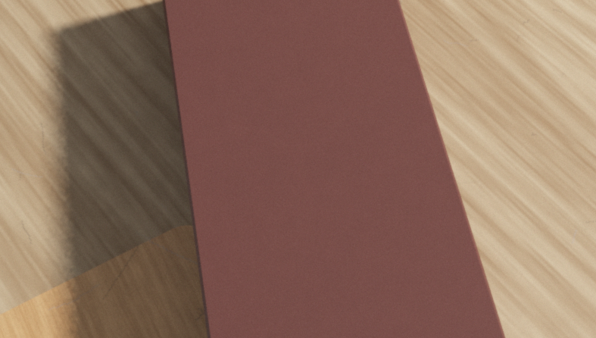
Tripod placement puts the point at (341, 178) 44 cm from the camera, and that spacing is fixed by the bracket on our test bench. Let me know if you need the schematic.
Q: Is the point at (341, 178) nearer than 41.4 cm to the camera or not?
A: Nope.
